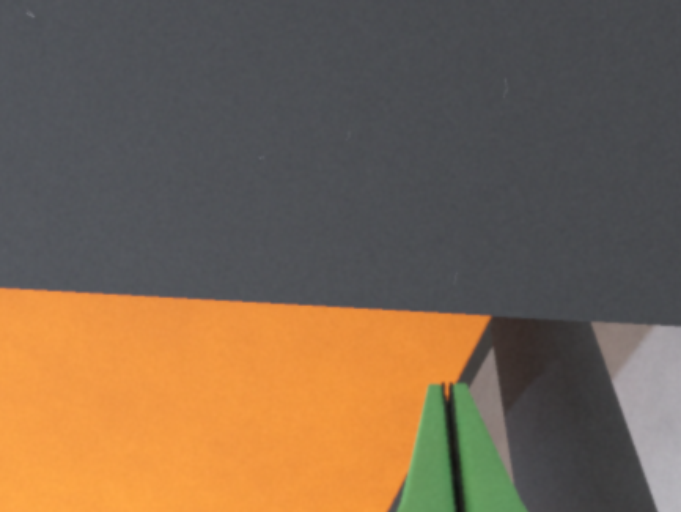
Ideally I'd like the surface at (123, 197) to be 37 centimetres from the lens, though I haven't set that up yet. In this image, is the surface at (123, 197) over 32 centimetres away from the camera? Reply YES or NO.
NO

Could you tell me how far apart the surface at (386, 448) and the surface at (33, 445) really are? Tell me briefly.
Straight line: 21 centimetres.

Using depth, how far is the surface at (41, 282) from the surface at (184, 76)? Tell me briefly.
approx 13 centimetres

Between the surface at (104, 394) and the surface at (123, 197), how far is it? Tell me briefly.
Roughly 14 centimetres.

